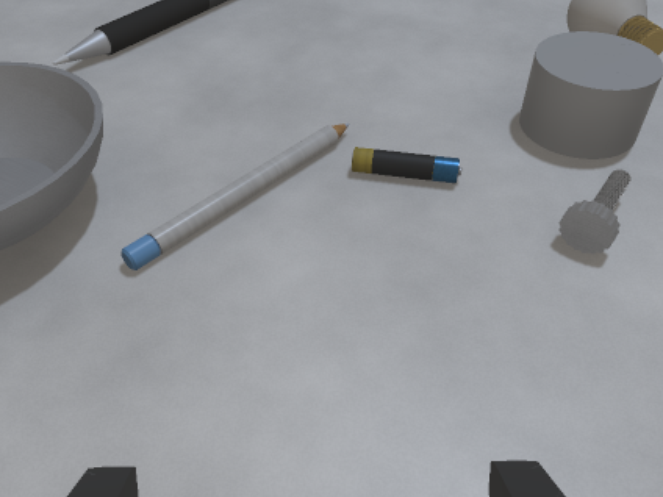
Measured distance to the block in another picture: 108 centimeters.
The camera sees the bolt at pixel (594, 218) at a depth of 22 centimeters.
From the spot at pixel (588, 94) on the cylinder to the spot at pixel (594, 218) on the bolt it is 6 centimeters.
